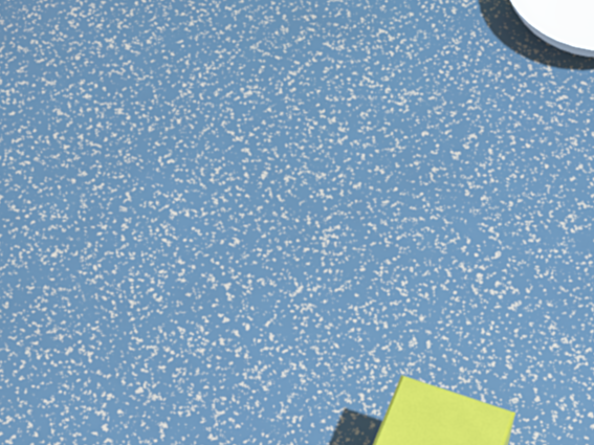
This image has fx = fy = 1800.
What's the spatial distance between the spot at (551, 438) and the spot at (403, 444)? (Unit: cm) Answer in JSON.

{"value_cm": 8.5}

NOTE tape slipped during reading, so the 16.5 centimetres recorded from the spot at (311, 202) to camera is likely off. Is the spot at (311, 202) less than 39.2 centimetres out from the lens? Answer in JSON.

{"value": false}

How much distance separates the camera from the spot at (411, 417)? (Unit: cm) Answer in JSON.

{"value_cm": 68.9}

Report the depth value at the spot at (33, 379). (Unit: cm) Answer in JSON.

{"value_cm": 74.9}

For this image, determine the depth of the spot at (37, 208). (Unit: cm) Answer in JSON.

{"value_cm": 80.1}

